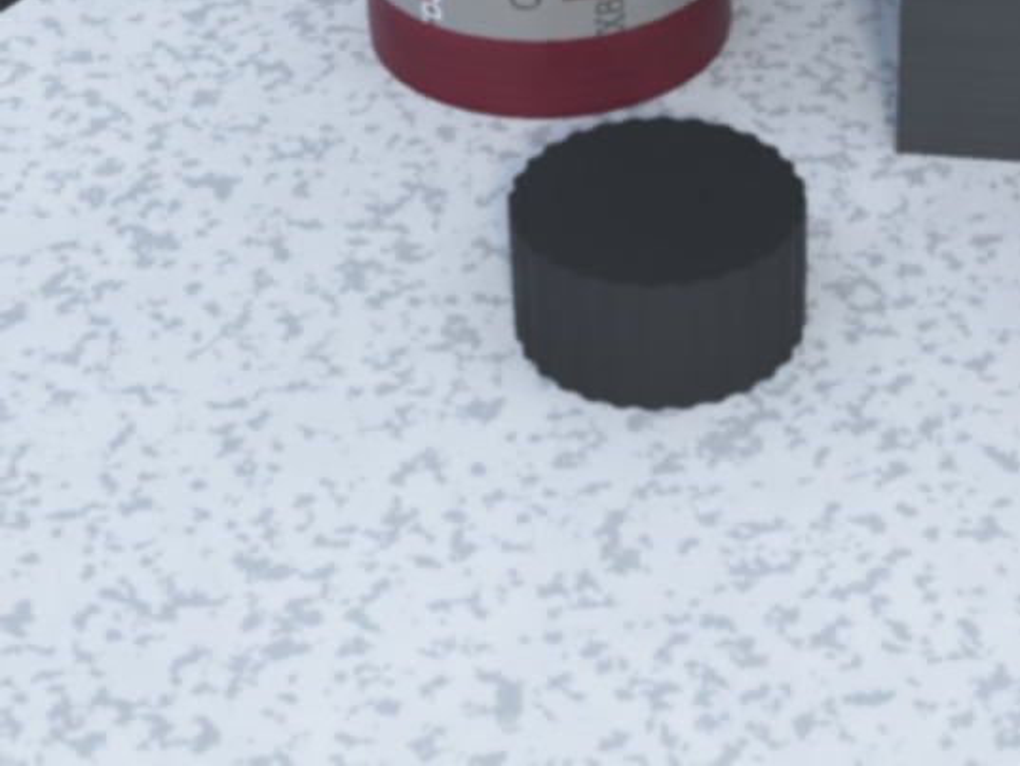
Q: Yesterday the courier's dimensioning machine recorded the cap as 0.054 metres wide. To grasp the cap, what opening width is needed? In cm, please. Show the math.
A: True span = 5.4 cm, as given
Answer: 5.4 cm
